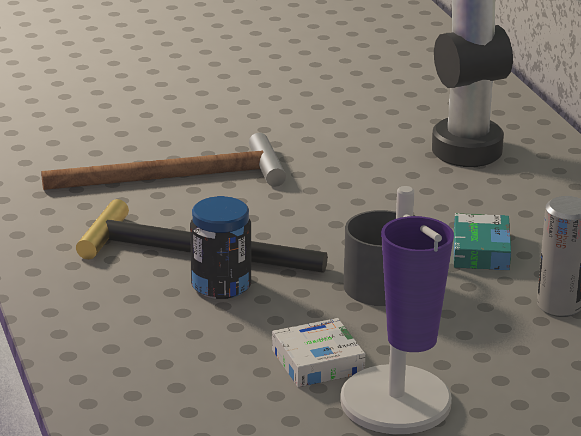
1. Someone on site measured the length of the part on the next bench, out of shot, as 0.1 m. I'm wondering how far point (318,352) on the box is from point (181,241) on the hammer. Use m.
0.3 m
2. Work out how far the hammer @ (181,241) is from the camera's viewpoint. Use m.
2.11 m
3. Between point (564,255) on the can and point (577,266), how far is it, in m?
0.02 m
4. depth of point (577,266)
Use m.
1.97 m
